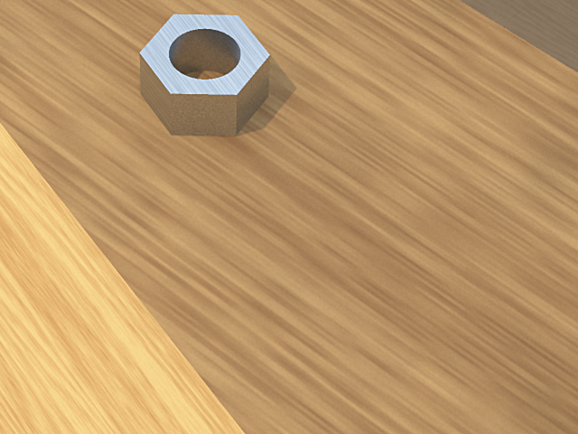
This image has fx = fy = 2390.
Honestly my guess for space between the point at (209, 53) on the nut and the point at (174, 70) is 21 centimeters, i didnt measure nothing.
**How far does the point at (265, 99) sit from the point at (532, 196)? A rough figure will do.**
approximately 10 centimeters

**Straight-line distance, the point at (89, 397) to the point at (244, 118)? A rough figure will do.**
approximately 13 centimeters

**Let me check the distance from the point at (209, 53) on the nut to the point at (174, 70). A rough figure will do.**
approximately 3 centimeters

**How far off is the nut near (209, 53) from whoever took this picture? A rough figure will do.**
approximately 83 centimeters

